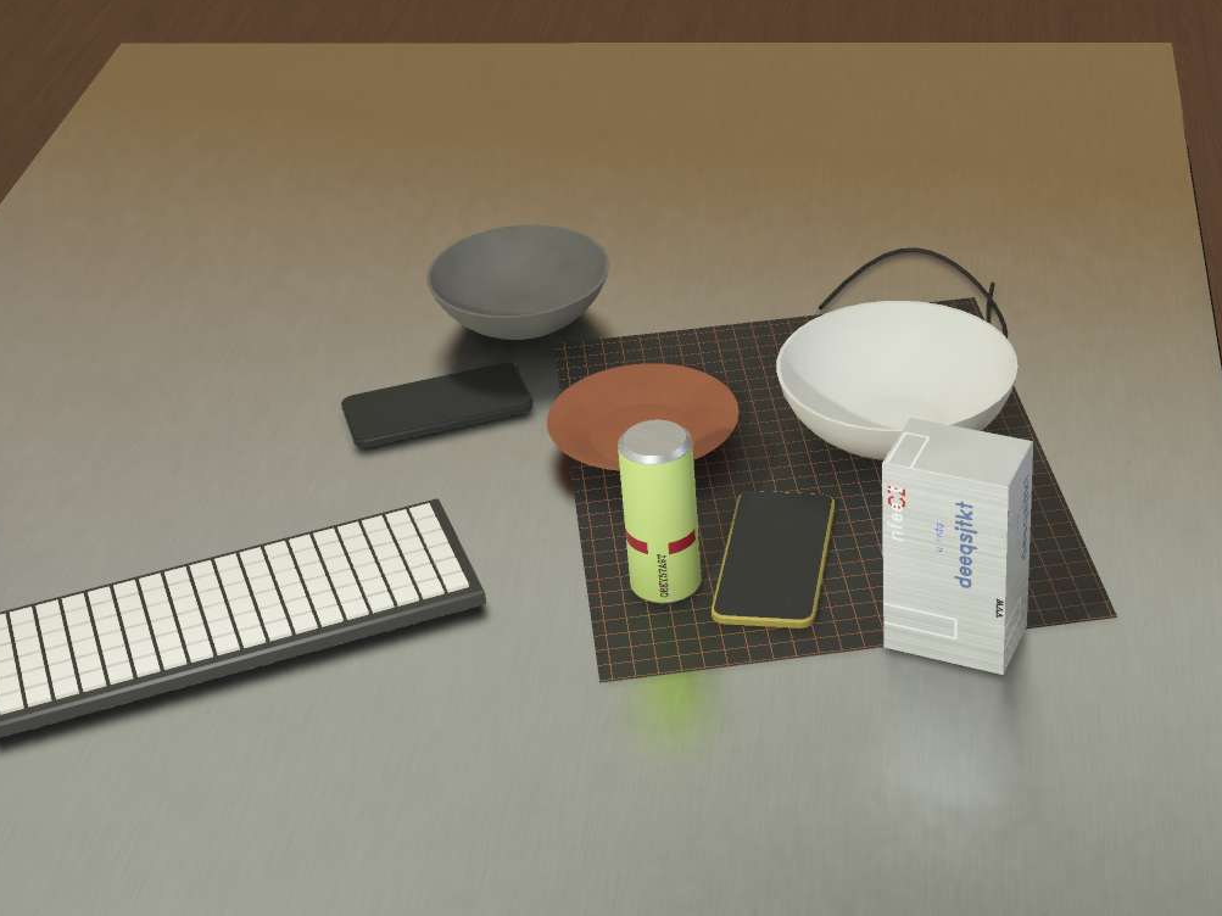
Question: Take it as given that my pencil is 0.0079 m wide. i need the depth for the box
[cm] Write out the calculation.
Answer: Real size ≈ 10.0 cm
Opposite edges: (883, 543), (1028, 548)
Apparent size = √((1028 - 883)² + (548 - 543)²) = 145 px
Focal length ≈ 2240 px
Distance = focal length × real size / apparent size = 2240 × 10.0 / 145 = 154.5 cm
